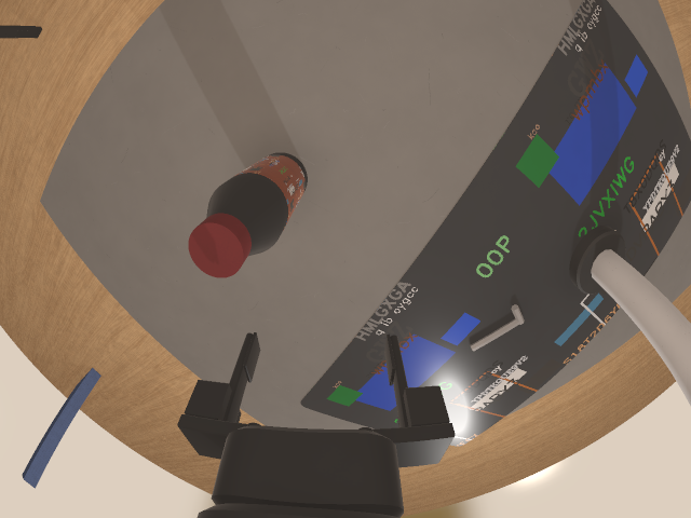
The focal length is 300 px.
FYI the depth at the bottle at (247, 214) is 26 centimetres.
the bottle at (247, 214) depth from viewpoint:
26 centimetres
